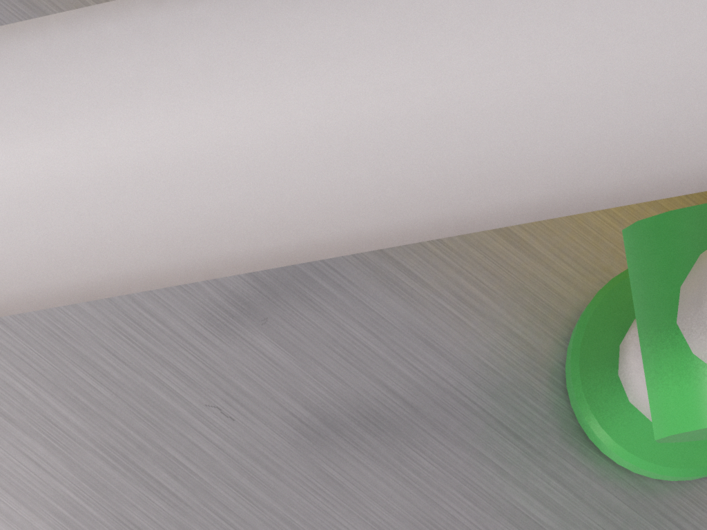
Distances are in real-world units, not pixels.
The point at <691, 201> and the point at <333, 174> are 28.9 inches apart.
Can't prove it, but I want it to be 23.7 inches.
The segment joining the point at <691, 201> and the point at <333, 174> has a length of 28.9 inches.
